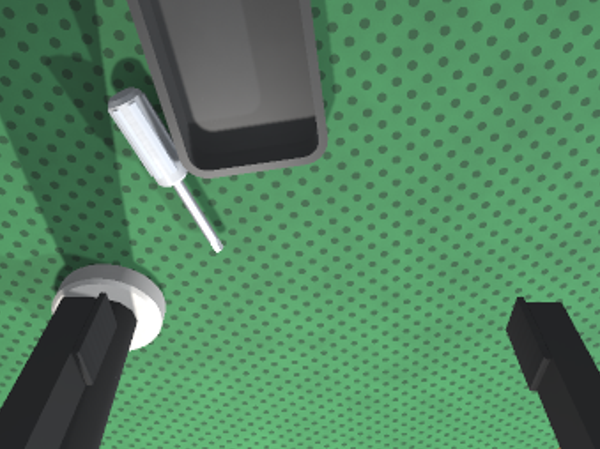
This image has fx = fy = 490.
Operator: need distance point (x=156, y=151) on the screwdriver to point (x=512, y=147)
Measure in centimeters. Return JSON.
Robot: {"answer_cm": 25}
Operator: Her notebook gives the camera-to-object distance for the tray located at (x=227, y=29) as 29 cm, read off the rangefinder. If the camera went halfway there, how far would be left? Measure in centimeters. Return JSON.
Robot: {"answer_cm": 14.5}
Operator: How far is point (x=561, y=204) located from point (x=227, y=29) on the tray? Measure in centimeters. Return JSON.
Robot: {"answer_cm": 28.3}
